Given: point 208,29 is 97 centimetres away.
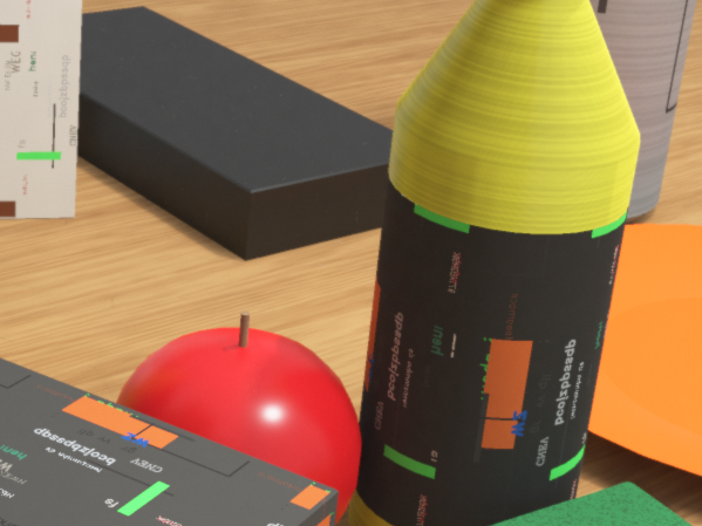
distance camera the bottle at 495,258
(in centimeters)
around 45.6 centimetres

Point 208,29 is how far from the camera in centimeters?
97 centimetres

